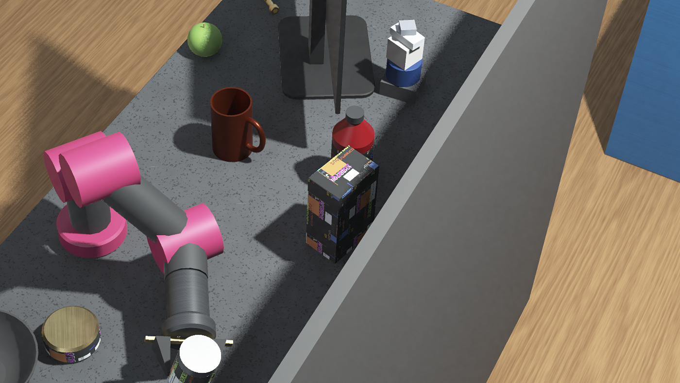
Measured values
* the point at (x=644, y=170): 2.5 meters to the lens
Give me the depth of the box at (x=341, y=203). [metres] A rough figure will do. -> Roughly 1.5 meters
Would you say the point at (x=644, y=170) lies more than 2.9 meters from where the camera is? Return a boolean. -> False
